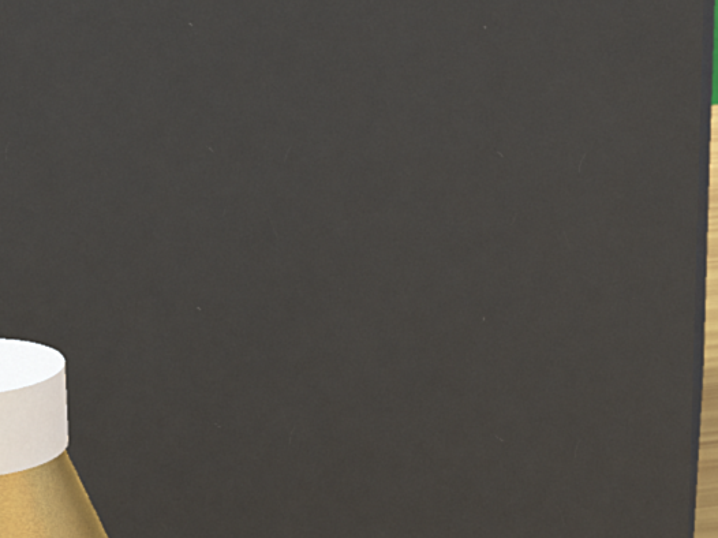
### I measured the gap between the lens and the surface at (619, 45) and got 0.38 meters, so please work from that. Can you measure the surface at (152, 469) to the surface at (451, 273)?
about 0.067 meters

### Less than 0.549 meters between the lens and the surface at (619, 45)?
yes

